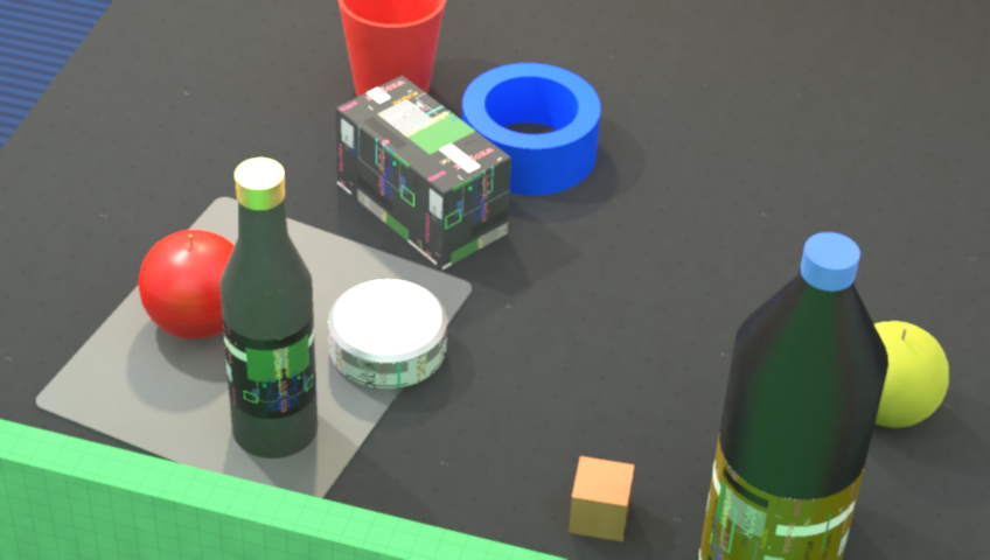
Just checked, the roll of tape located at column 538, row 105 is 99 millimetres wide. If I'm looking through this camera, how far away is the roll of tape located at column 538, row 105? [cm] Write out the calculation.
Physical size ≈ 9.9 cm (as stated)
Edge pixels: (473, 128), (598, 128)
Size in pixels = 598 − 473 = 125 px
Focal length ≈ 1980 px
Depth = focal length × physical size ÷ size in pixels = 1980 × 9.9 ÷ 125 = 156.8 cm
